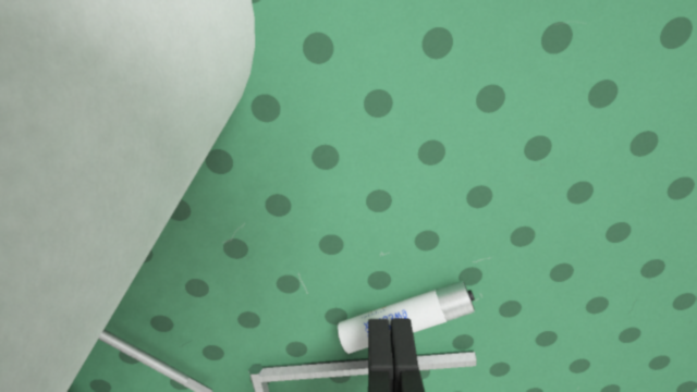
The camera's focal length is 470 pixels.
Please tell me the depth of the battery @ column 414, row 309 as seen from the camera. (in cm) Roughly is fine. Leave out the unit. 15
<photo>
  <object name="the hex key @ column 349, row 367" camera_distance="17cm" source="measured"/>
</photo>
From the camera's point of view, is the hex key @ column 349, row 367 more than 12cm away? yep
